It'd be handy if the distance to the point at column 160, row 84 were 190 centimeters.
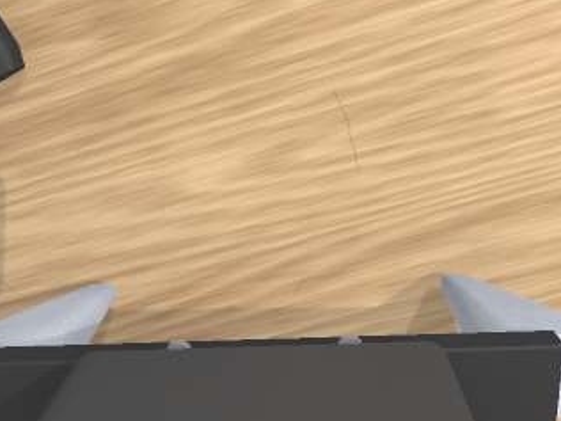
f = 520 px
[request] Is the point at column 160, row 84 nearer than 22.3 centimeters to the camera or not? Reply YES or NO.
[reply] YES.
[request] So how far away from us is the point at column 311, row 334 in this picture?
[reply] Approximately 17.4 centimeters.
